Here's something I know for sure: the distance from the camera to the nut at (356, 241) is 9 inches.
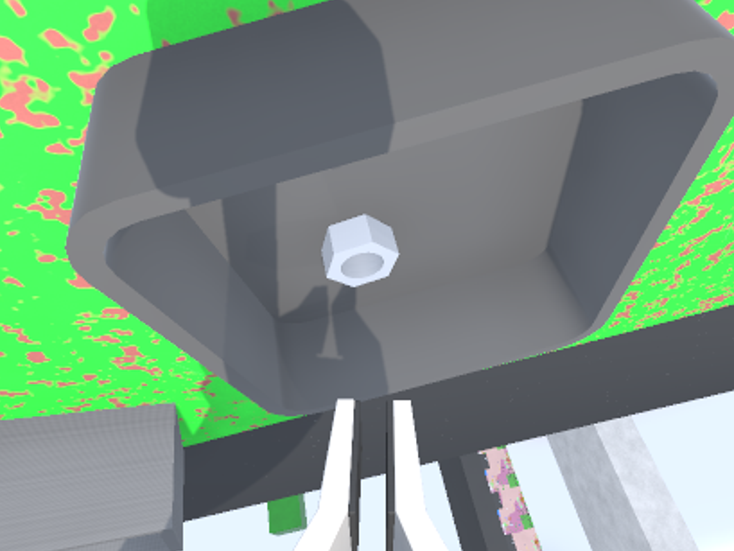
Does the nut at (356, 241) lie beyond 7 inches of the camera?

yes

